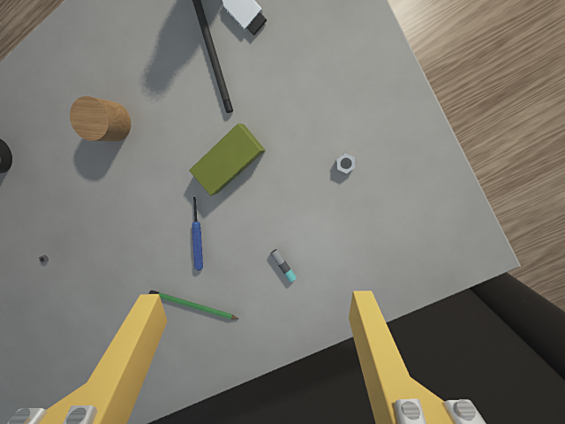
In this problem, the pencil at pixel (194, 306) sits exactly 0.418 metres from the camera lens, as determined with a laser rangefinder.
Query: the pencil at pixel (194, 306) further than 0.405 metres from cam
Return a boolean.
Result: True
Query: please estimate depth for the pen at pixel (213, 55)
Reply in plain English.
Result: The camera is 0.339 metres from the pen at pixel (213, 55).
